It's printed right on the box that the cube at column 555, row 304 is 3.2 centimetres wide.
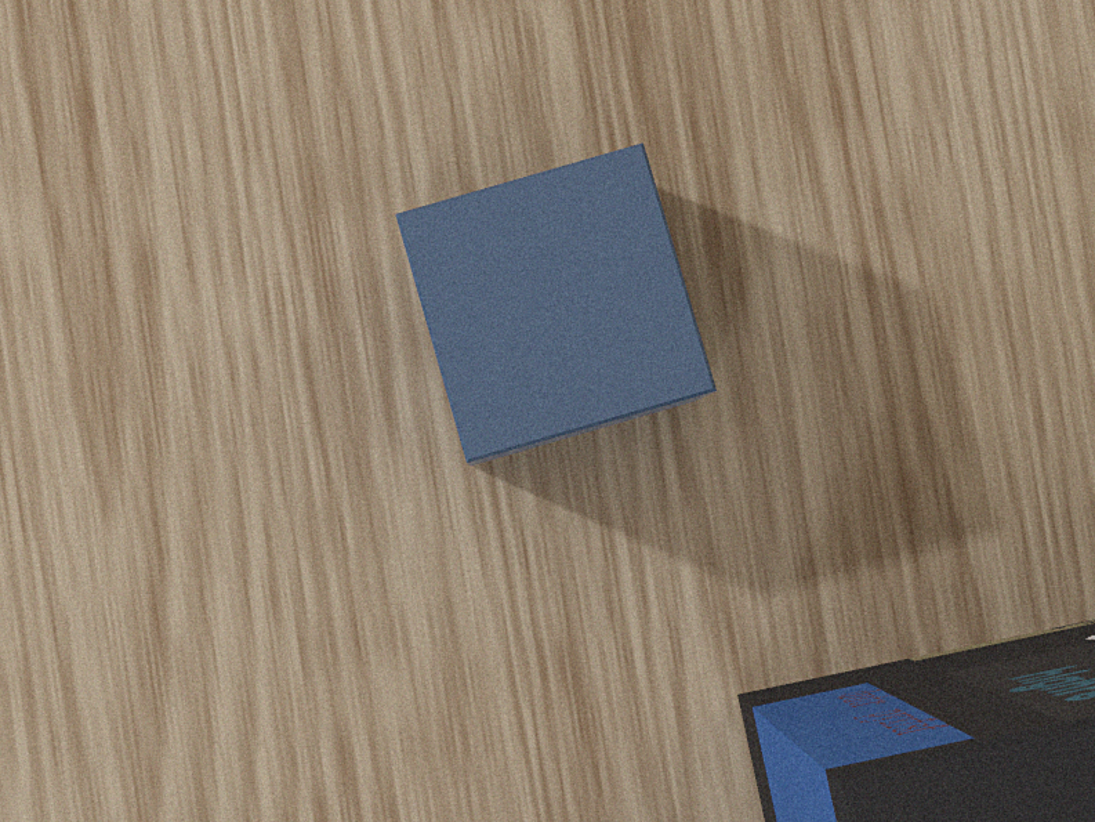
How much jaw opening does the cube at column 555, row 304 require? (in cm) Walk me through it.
True span ≈ 3.2 cm (from the question)
So the width is 3.2 cm.
